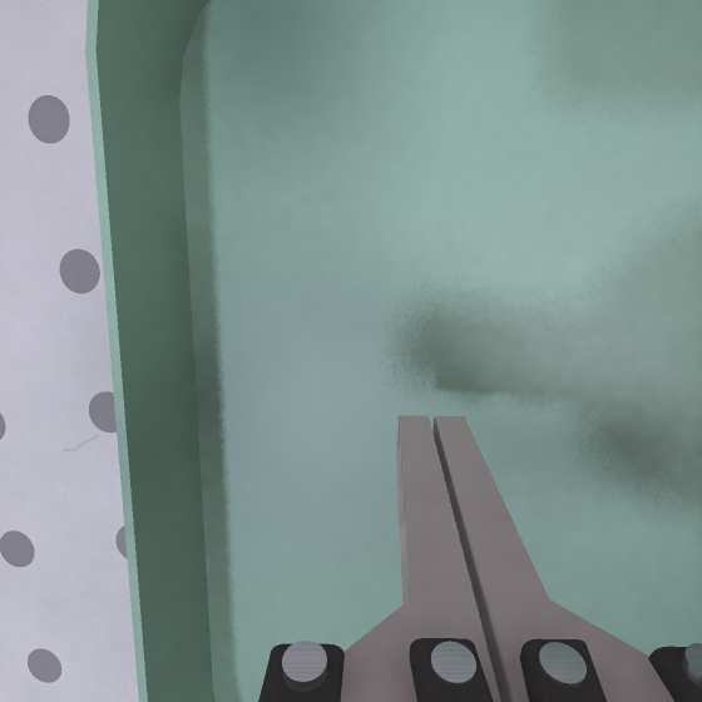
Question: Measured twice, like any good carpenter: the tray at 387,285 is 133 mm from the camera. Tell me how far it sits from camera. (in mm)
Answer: 133

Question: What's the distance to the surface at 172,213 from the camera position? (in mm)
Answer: 131

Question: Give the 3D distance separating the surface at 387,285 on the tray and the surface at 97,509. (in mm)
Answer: 109

